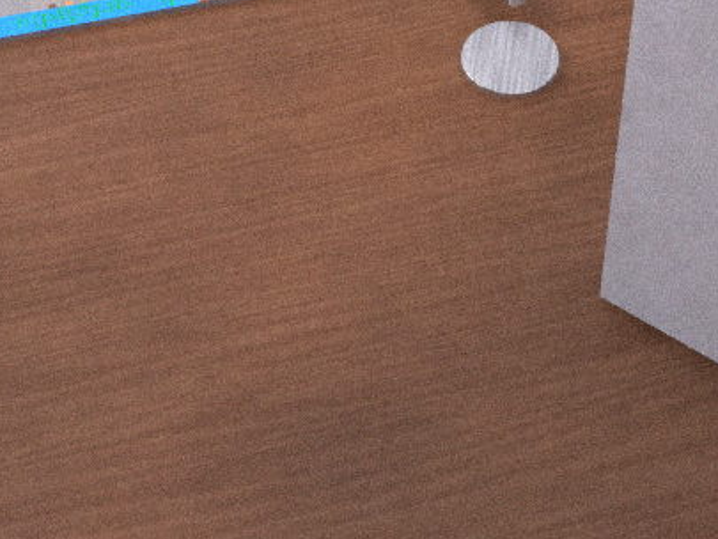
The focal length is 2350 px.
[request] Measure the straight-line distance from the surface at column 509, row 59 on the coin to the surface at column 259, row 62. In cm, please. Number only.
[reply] 6
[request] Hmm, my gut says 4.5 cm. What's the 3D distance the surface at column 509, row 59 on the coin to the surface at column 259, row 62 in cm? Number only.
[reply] 6
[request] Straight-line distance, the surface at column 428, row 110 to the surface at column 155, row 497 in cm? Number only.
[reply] 12
